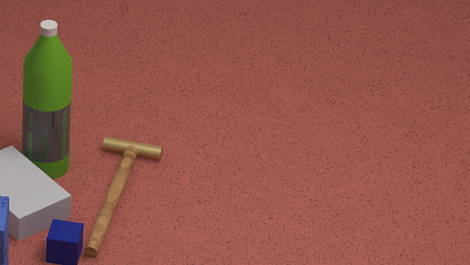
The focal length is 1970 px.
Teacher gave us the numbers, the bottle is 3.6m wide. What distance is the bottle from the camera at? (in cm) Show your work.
3.6m can't be right, so I'll go by the picture.
Actual size ≈ 8.5 cm
Endpoints: (23, 99), (70, 100)
Apparent size = √((70 - 23)² + (100 - 99)²) = 47 px
Depth = focal length × actual size / apparent size = 1970 × 8.5 / 47 = 356.3 cm
